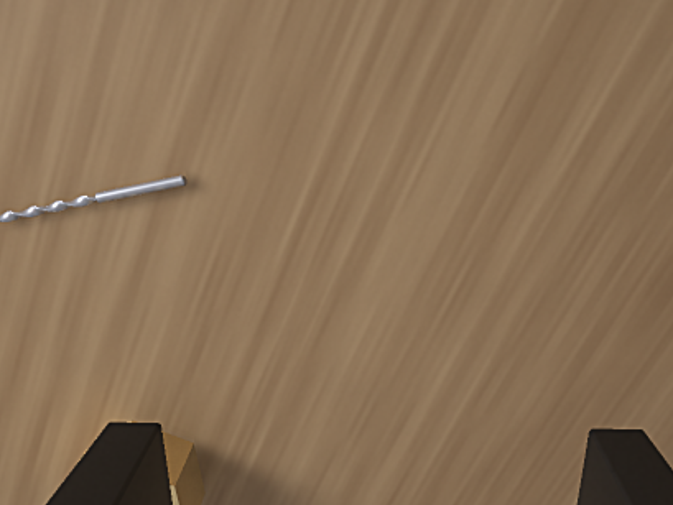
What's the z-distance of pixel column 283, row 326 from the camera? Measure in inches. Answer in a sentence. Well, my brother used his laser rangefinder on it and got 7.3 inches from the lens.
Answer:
The camera sees pixel column 283, row 326 at a depth of 7.3 inches.
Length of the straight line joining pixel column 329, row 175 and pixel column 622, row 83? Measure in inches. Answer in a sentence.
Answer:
Between pixel column 329, row 175 and pixel column 622, row 83, the distance is 3.4 inches.
